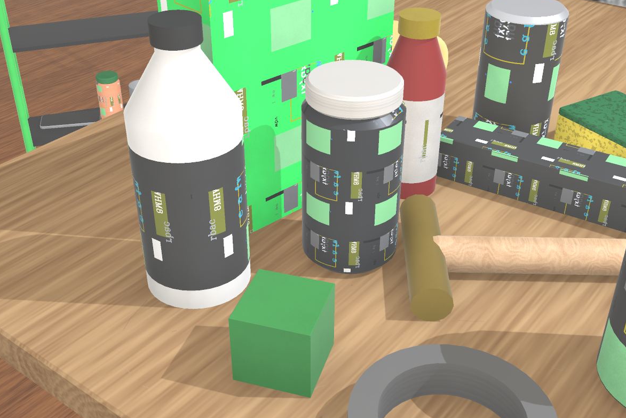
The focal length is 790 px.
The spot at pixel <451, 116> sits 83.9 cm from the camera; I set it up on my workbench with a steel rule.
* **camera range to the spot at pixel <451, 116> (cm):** 83.9
